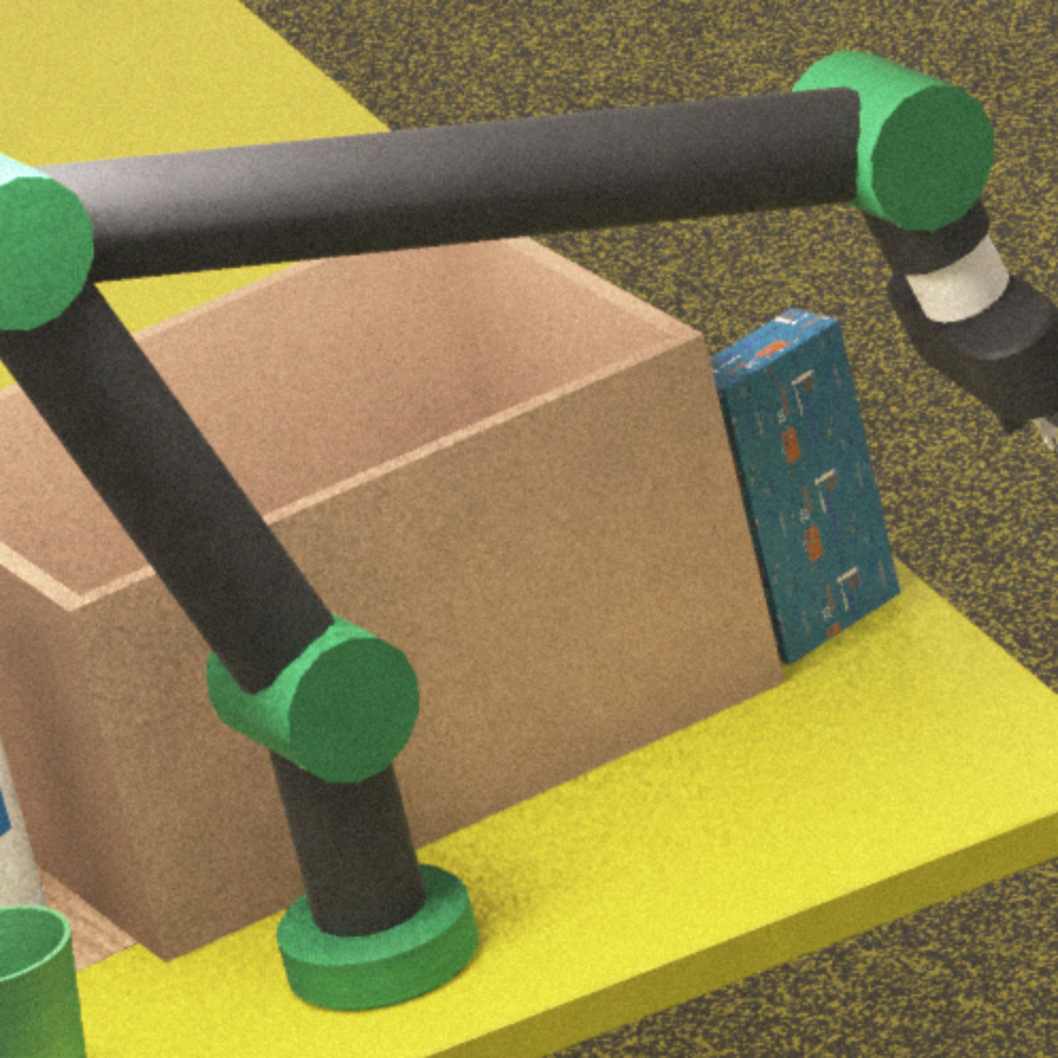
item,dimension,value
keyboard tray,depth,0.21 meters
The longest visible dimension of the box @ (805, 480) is 0.18 meters.
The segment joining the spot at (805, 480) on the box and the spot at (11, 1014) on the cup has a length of 0.6 meters.
